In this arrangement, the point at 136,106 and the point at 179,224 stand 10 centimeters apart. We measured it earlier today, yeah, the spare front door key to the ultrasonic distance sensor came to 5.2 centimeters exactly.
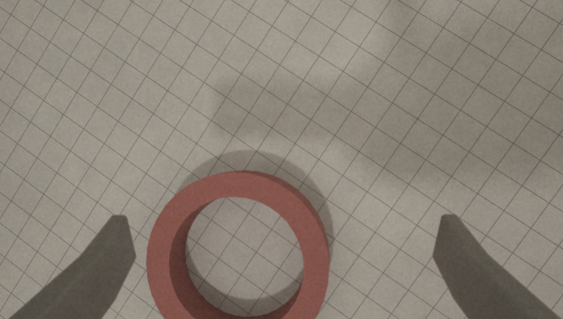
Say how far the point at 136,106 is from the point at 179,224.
10 centimeters.

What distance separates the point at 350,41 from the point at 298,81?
Around 4.6 centimeters.

